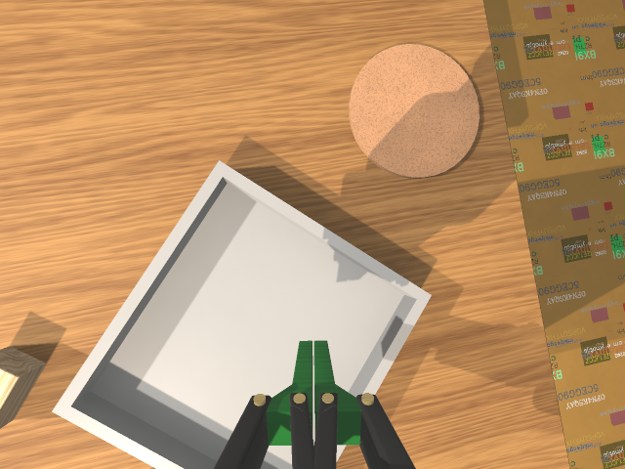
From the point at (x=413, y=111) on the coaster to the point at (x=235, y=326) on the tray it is 18.1 centimeters.
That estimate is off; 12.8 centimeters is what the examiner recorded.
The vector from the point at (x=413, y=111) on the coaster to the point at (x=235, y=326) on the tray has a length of 12.8 centimeters.
